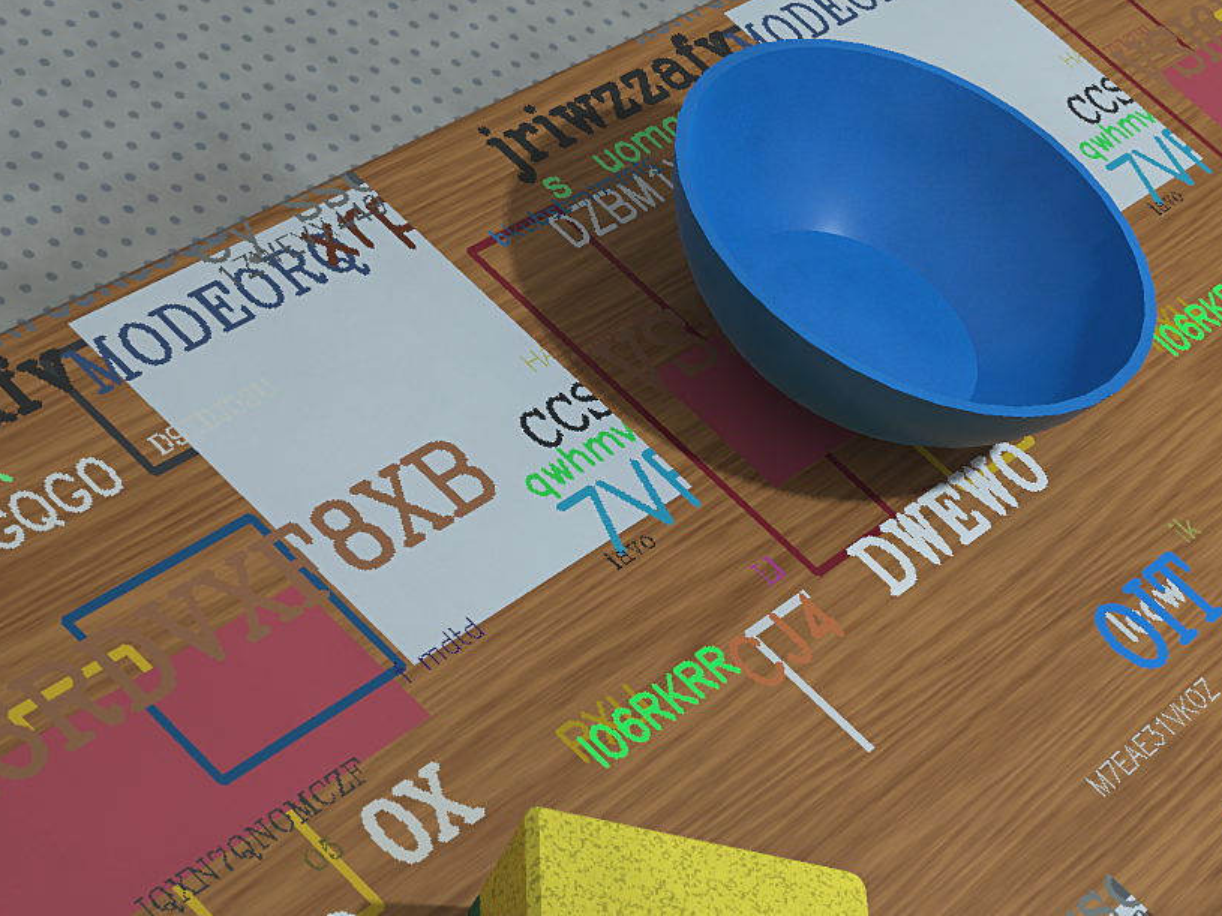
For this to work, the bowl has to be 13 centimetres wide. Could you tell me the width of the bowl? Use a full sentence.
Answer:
Measured across, the bowl comes to 11.7 centimetres.
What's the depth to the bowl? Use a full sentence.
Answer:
The bowl is at a depth of 81.9 centimetres.
